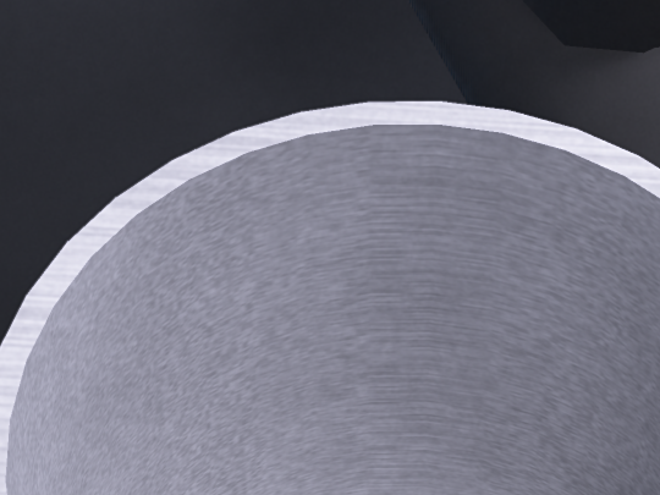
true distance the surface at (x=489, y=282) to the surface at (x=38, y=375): 5.7 centimetres.
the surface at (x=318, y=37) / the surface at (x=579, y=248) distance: 40.8 centimetres.
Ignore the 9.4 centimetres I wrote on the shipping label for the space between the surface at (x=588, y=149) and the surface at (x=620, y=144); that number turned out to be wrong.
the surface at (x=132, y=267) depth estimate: 26 centimetres.
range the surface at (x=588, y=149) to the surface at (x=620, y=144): 15.2 centimetres.
